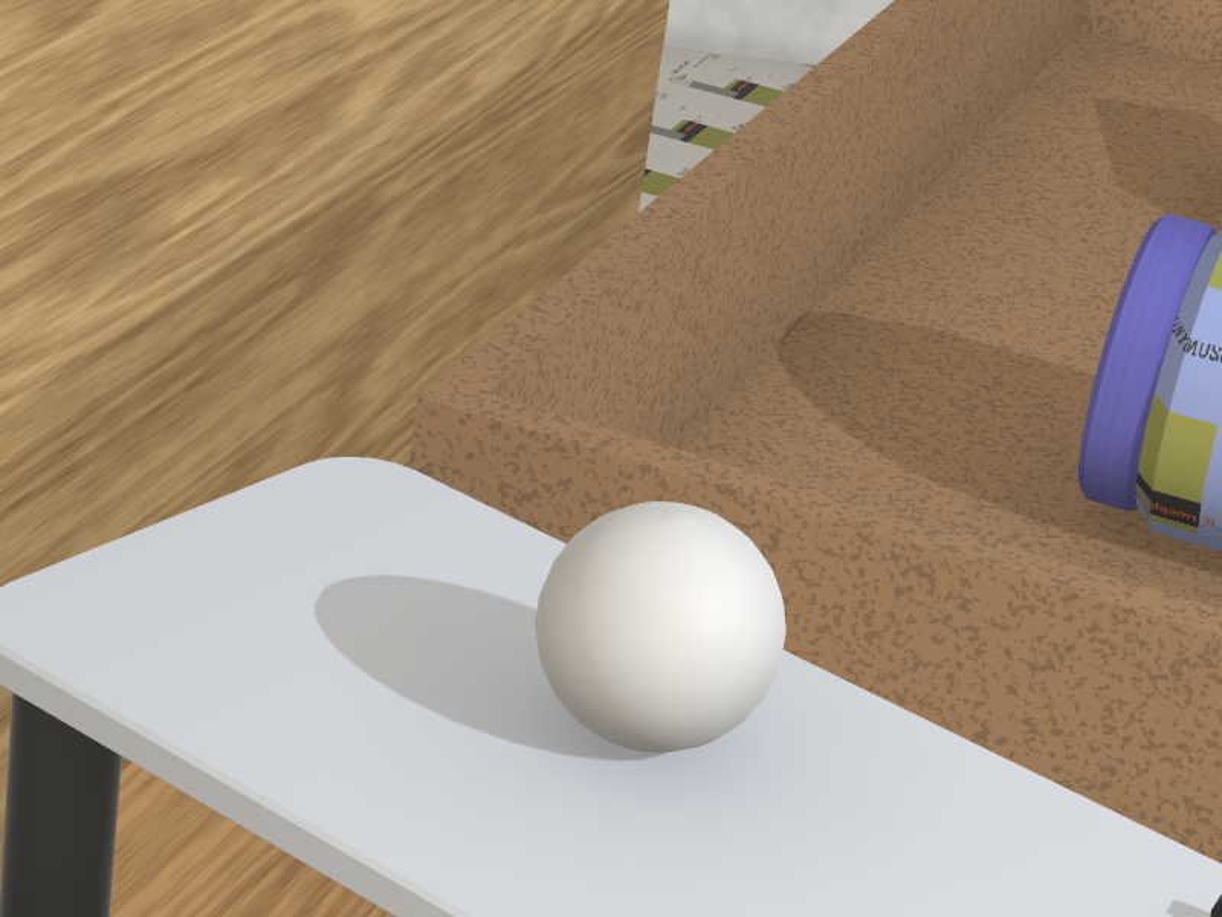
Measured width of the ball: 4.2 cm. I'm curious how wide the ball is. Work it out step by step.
Actual size ≈ 4.2 cm (as stated)
There's nothing to calculate: the width is 4.2 cm.
